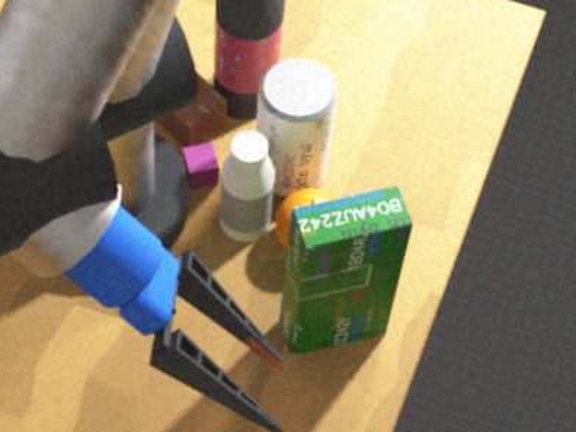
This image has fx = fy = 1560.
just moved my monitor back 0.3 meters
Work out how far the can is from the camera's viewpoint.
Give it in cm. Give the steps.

Physical size: about 6.3 cm
Edges: (256, 123), (330, 131)
Size in the image = sqrt((330 - 256)^2 + (131 - 123)^2) = 74 px
Distance = focal length * physical size / size in the image = 1560 * 6.3 / 74 = 132.8 cm
